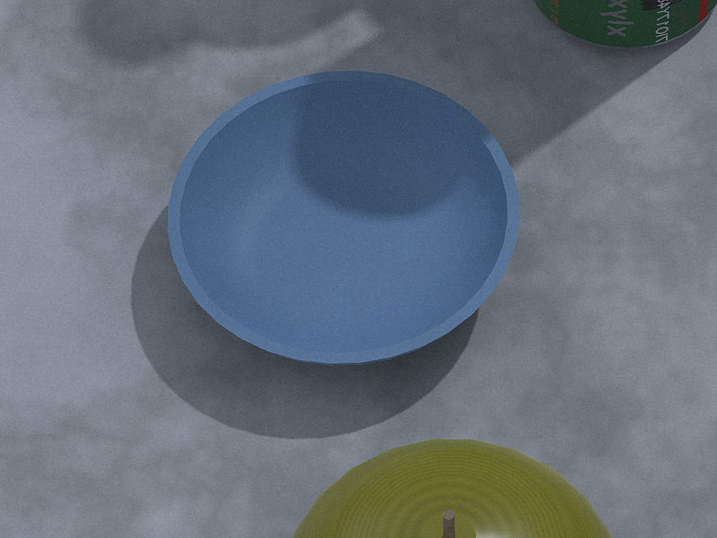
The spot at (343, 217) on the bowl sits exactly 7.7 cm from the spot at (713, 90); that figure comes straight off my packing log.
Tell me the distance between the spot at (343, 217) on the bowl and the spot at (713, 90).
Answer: The stated value is 7.7 cm.
